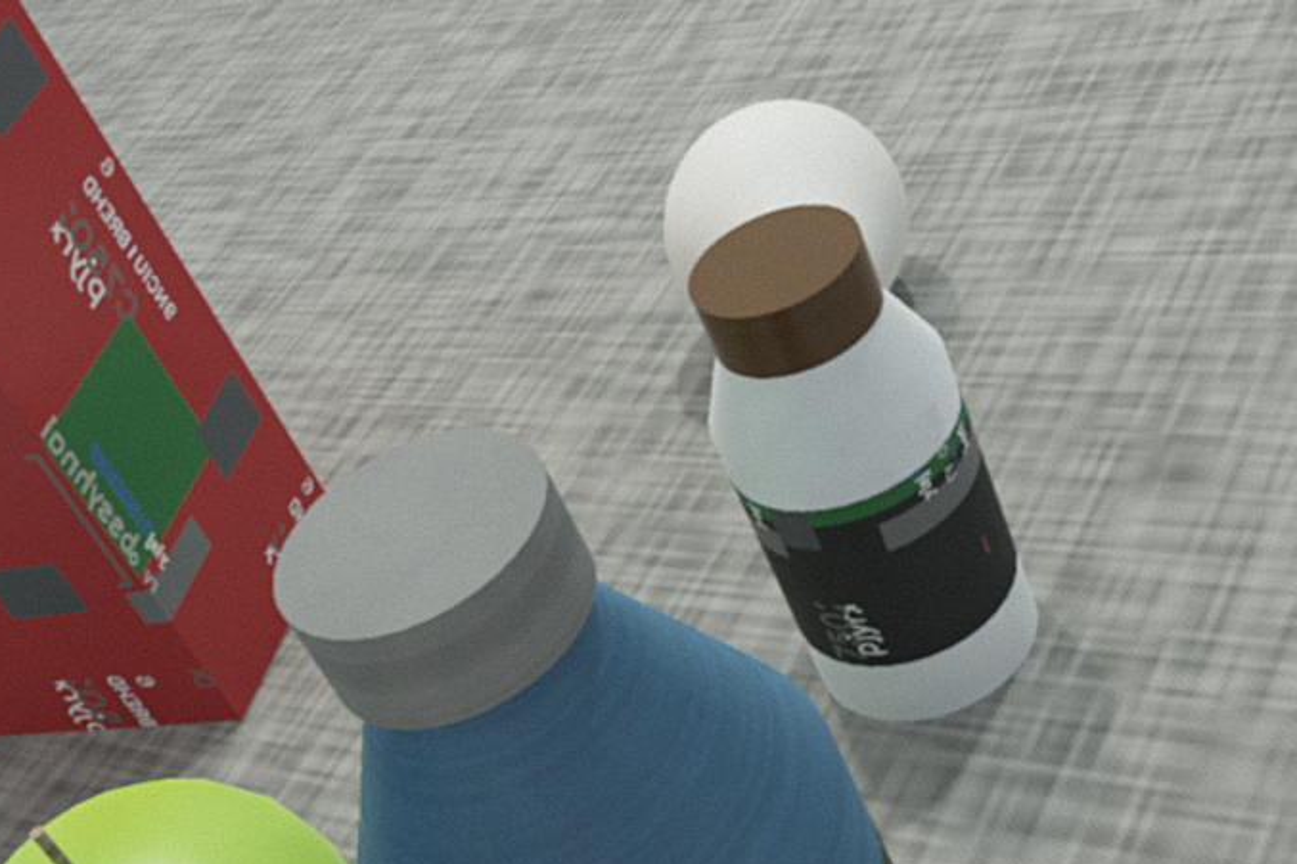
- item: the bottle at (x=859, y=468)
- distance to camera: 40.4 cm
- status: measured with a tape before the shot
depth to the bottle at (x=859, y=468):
40.4 cm
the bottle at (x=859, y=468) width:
4.9 cm
